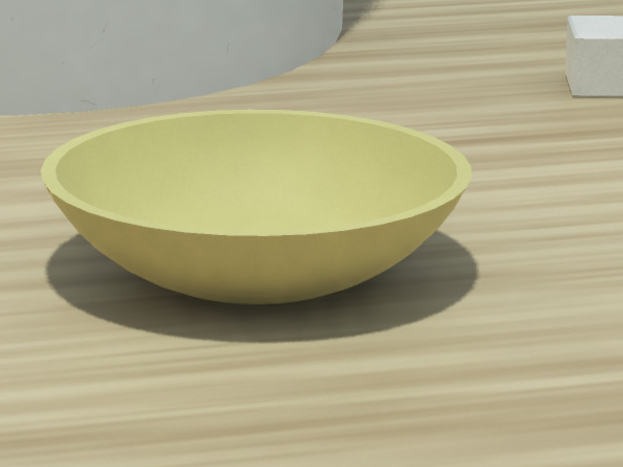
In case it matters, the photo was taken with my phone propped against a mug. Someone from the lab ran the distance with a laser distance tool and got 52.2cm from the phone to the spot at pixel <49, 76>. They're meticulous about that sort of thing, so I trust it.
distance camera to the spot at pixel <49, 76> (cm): 52.2
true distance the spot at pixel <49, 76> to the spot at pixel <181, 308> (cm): 11.9
